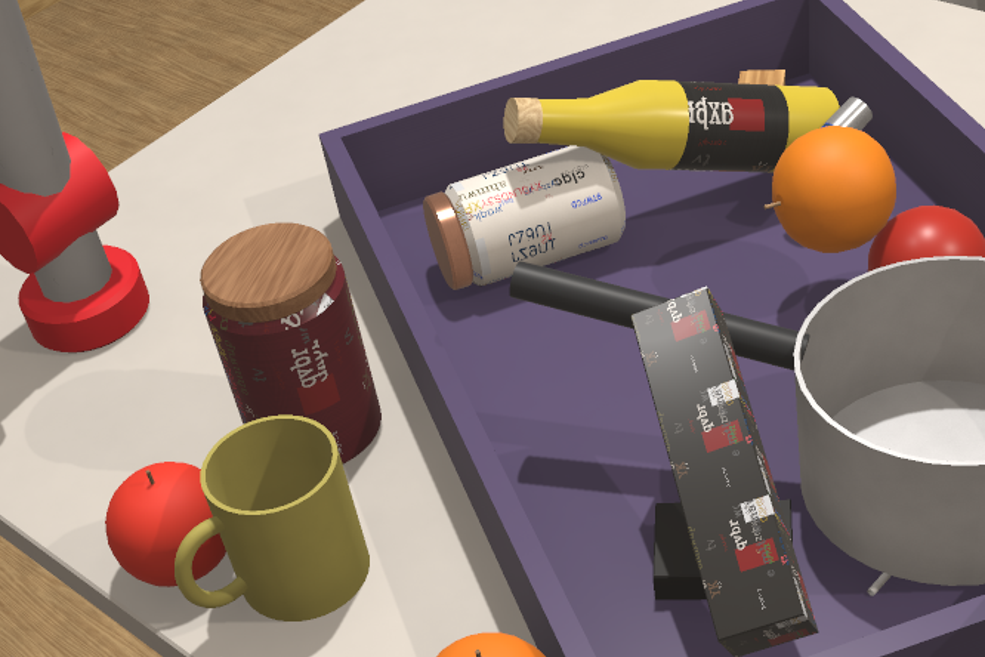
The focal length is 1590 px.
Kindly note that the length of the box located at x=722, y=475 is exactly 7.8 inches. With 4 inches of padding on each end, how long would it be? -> 15.8 inches
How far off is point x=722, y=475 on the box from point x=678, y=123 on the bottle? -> Around 13.2 inches
